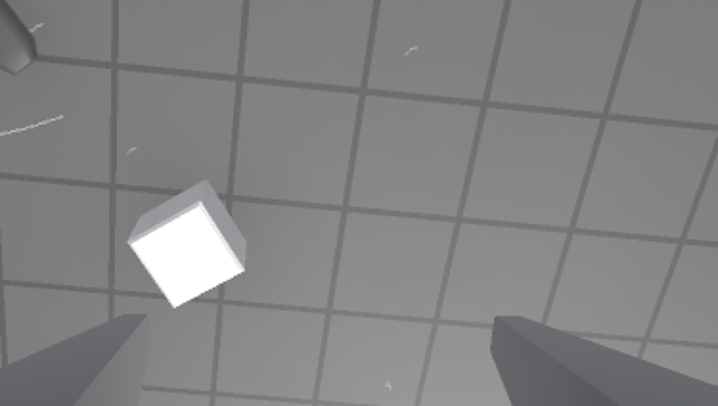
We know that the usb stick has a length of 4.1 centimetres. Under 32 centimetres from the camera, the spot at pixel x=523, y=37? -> yes
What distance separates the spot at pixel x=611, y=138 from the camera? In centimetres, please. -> 27 centimetres
